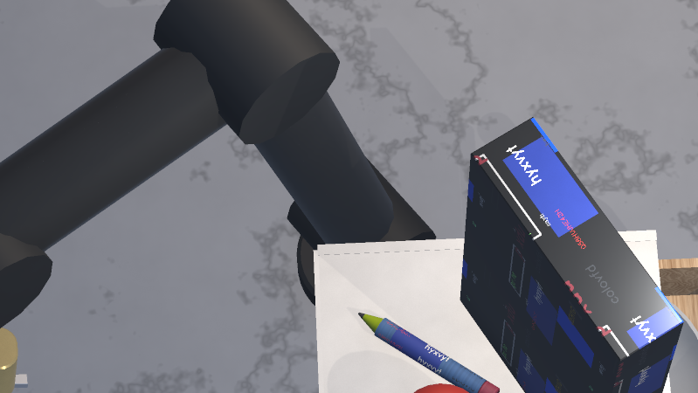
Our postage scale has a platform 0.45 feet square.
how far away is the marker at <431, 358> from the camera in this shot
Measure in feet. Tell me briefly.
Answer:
The marker at <431, 358> sits 6.6 feet from the camera.
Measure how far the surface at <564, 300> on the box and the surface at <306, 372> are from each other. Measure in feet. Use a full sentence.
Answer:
Measured in 3D, the distance from the surface at <564, 300> on the box to the surface at <306, 372> is 2.5 feet.
